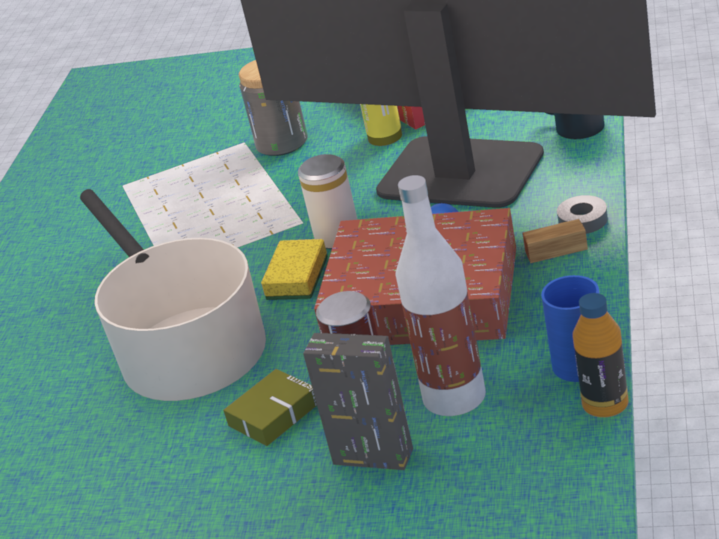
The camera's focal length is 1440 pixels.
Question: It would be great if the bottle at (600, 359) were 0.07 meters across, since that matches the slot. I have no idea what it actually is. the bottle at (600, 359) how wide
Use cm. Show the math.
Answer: Depth ~ 160.5 cm
Edge pixels: (576, 357), (623, 352)
Size in pixels = sqrt((623 - 576)**2 + (357 - 352)**2) = 47 px
Actual size = depth * size in pixels / focal length = 160.5 * 47 / 1440 = 5.2 cm
